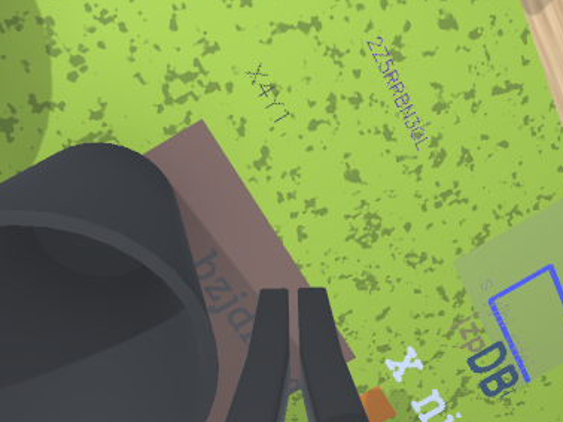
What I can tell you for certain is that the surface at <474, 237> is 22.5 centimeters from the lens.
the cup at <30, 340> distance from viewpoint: 16.5 centimeters
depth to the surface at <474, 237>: 22.5 centimeters
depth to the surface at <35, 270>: 18.6 centimeters
